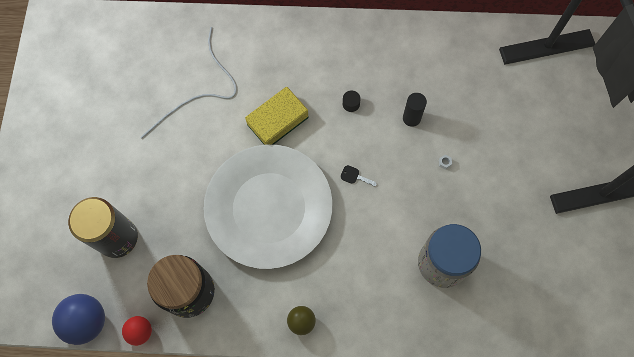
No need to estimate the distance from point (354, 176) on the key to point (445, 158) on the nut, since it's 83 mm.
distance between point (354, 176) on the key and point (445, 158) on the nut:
83 mm.
